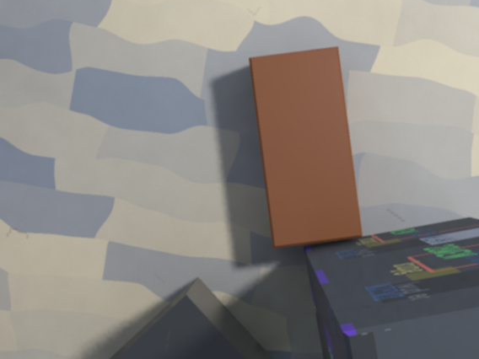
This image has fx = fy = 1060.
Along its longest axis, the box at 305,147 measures 66 mm.
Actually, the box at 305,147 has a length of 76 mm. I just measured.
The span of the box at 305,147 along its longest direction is 76 mm.
